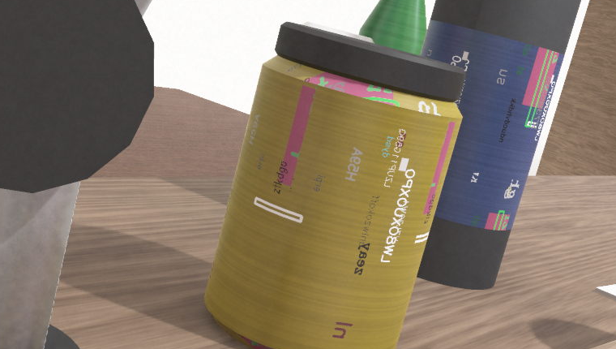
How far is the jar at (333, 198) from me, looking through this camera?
34.6 centimeters
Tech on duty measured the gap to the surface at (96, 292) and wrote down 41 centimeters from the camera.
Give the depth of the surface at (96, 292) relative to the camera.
41 centimeters
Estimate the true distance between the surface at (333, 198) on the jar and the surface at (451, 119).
6.3 centimeters
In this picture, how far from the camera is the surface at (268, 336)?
38.1 centimeters
